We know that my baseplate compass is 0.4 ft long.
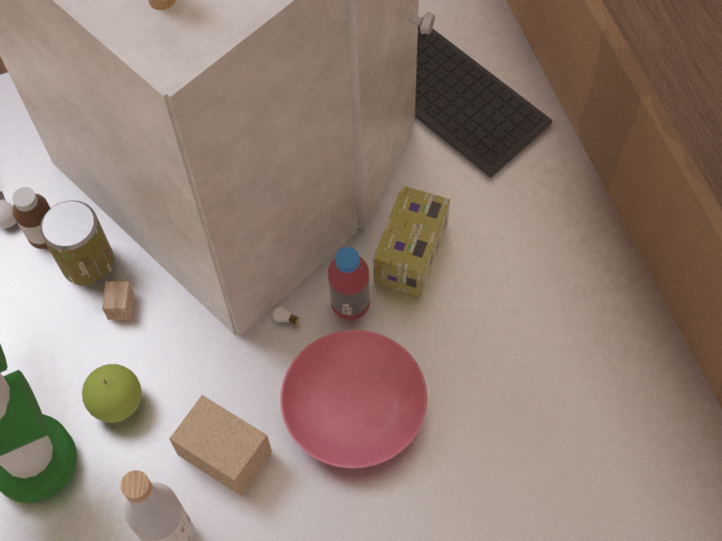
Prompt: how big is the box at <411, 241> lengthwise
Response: 0.4 ft

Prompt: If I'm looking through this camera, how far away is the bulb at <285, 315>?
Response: 4.9 ft

